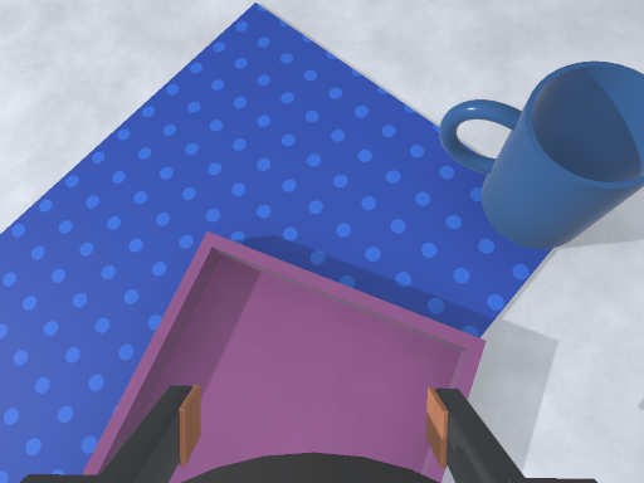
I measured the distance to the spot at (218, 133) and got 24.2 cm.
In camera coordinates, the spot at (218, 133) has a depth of 24.2 cm.
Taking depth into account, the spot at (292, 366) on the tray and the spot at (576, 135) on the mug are 15.8 cm apart.
